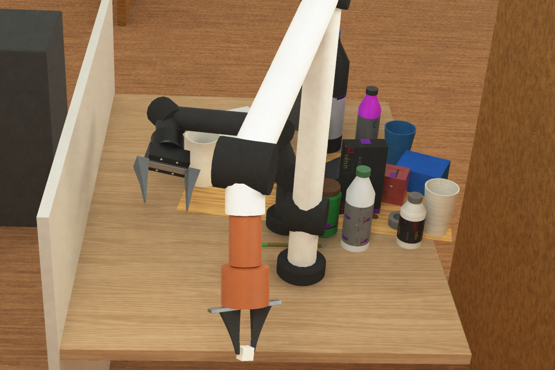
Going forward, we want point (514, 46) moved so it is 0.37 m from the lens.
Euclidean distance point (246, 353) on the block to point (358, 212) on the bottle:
0.67 m
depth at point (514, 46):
2.47 m
